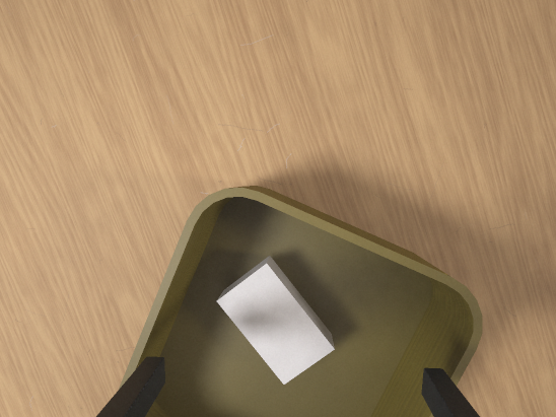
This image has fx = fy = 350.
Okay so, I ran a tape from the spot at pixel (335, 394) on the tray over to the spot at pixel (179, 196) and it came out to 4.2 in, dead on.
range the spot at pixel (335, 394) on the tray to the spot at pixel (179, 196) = 4.2 in
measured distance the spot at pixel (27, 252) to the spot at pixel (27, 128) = 2.1 in
